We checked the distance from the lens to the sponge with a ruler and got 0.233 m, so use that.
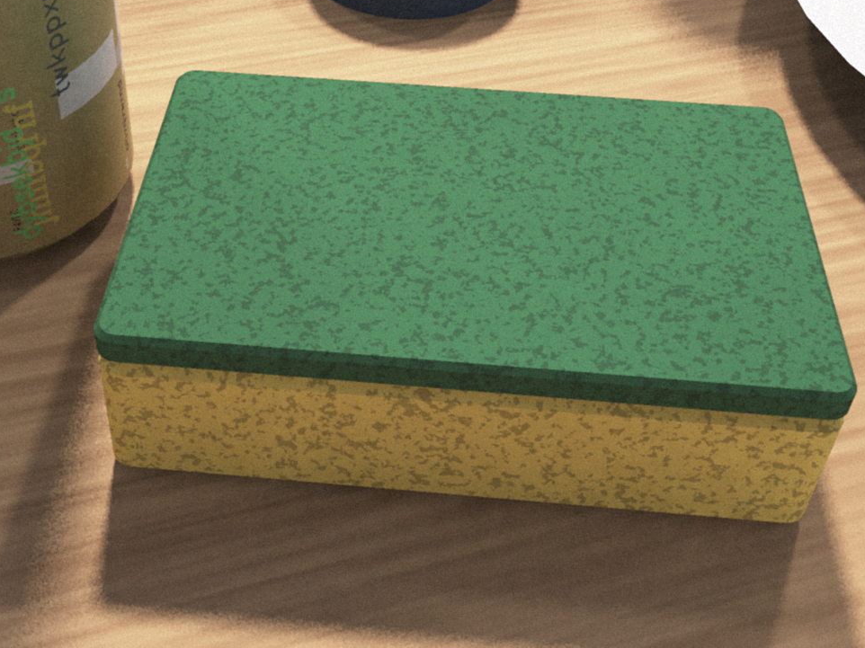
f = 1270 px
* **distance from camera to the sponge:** 0.233 m
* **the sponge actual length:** 0.133 m
